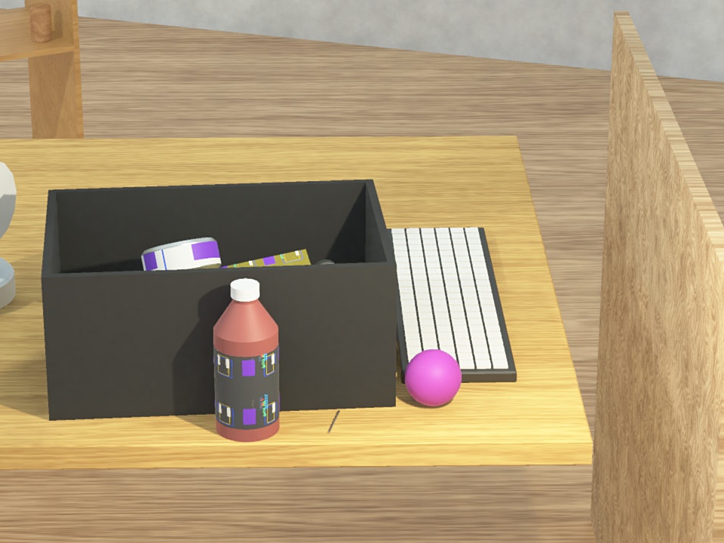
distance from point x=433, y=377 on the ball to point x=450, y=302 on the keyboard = 0.3 m
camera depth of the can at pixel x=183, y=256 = 2.5 m
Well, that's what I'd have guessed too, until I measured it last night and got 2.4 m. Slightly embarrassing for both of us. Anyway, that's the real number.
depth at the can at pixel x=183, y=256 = 2.4 m
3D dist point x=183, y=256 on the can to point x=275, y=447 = 0.2 m
